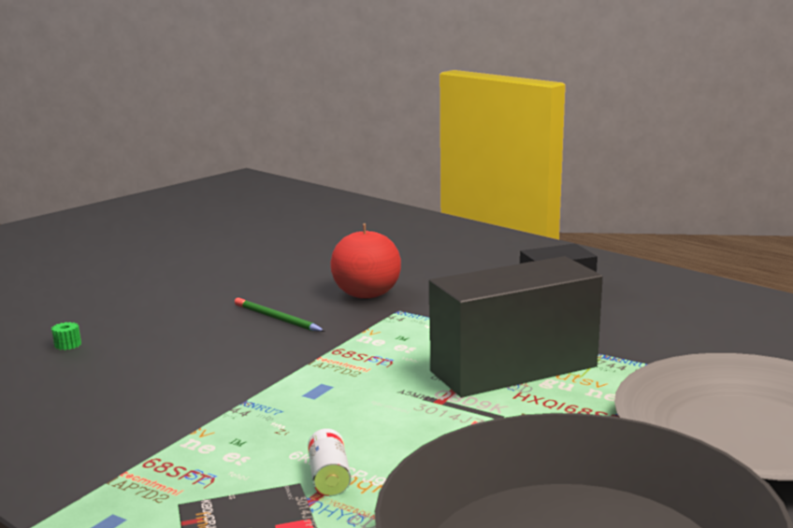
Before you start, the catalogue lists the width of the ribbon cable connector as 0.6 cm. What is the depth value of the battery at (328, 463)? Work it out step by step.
Actual span: about 2.5 cm
Edges: (310, 466), (346, 459)
Span in pixels = sqrt((346 - 310)^2 + (466 - 459)^2) = 37 px
Focal length: about 1000 px
Distance from the camera = focal length * actual span / span in pixels = 1000 * 2.5 / 37 = 67.6 cm
